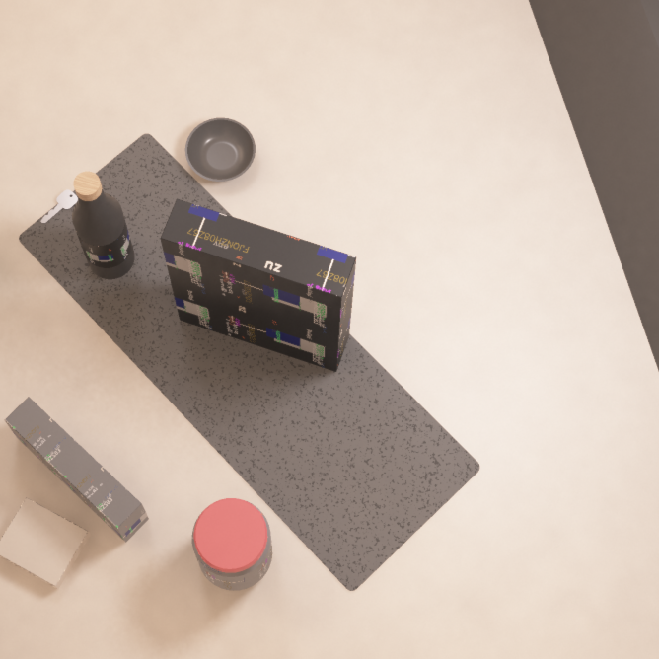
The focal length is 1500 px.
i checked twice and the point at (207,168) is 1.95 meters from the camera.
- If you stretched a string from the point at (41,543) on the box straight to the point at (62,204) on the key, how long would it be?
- Around 0.44 meters.
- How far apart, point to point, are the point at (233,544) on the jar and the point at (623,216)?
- Around 0.64 meters.
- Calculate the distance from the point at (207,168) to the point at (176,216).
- Around 0.33 meters.
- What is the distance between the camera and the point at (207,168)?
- 1.95 meters.
